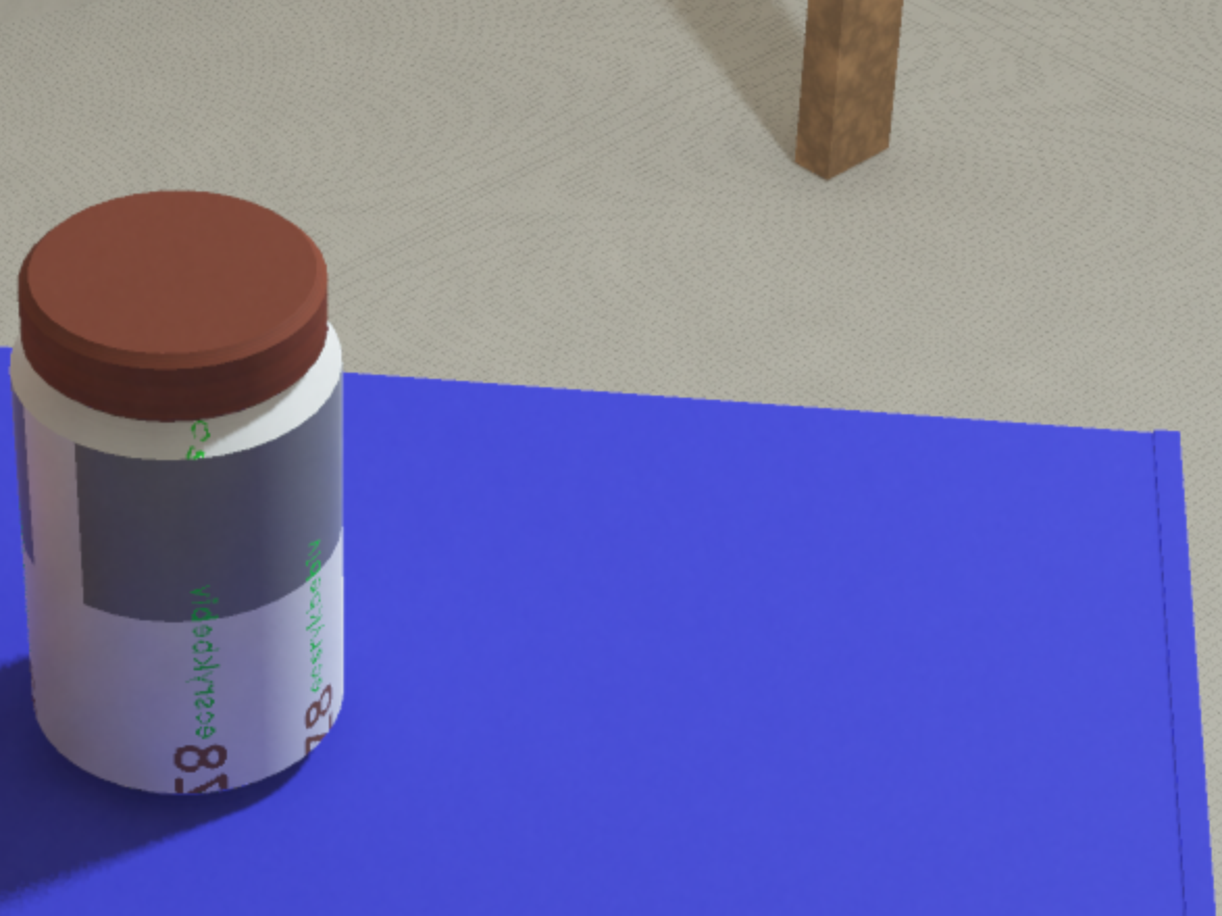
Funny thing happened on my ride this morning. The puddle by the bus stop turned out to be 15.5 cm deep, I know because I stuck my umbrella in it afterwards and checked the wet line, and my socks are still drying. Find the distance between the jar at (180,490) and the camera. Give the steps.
Real span ≈ 5.9 cm
Endpoints: (19, 495), (342, 489)
Apparent span = √((342 - 19)² + (495 - 489)²) = 323 px
Focal length ≈ 3760 px
Distance from the camera = focal length × real span / apparent span = 3760 × 5.9 / 323 = 68.7 cm
